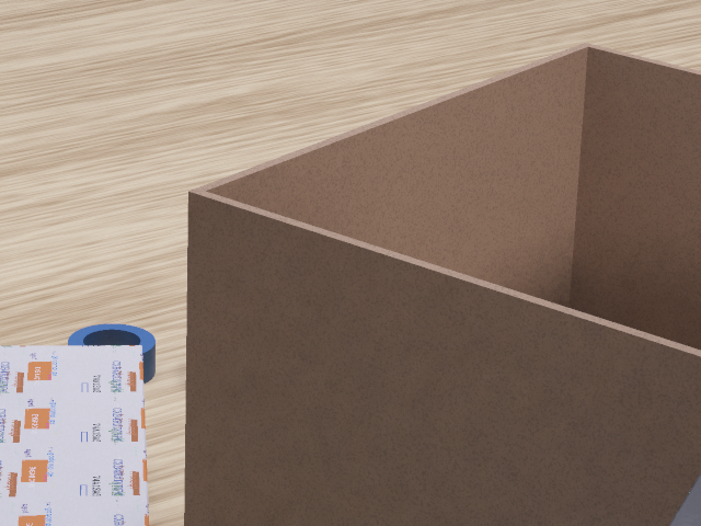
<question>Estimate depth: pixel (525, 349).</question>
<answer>97.2cm</answer>
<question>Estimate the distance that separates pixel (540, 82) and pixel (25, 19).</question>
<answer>88.5cm</answer>
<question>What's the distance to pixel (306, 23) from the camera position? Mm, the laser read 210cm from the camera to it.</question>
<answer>210cm</answer>
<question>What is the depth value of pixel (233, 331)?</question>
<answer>108.4cm</answer>
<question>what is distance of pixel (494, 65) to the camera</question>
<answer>201.1cm</answer>
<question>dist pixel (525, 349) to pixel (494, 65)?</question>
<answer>104.3cm</answer>
